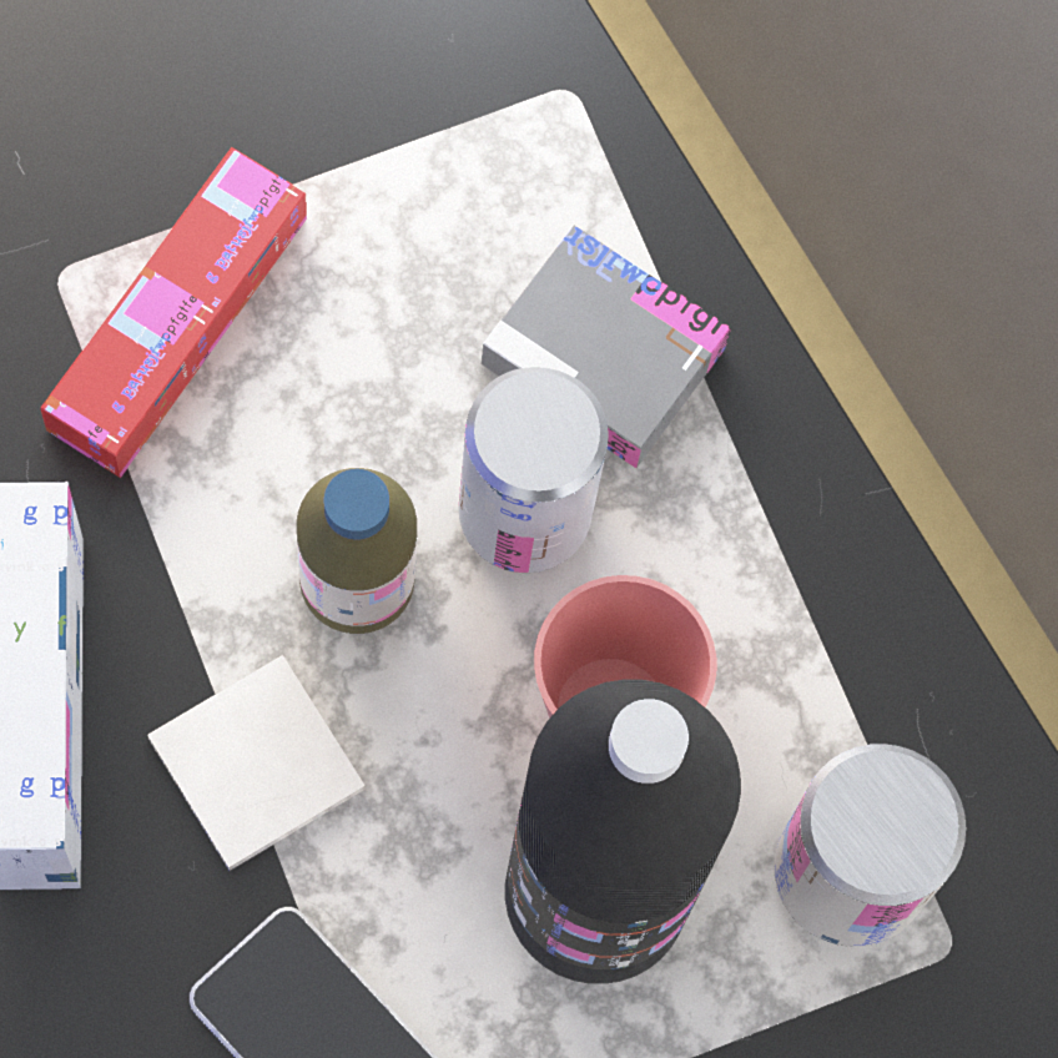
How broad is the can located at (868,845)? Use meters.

0.07

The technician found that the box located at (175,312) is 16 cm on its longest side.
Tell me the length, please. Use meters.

0.16

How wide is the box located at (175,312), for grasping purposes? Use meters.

0.05

